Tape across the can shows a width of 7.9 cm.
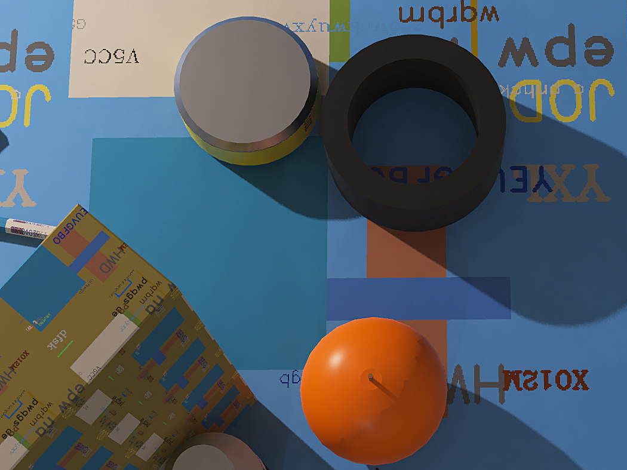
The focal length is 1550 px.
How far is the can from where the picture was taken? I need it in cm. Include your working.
Physical size ~ 7.9 cm (given)
Edges: (179, 114), (316, 68)
Size in pixels = sqrt((316 - 179)**2 + (114 - 68)**2) = 145 px
Distance = focal length * physical size / size in pixels = 1550 * 7.9 / 145 = 84.4 cm
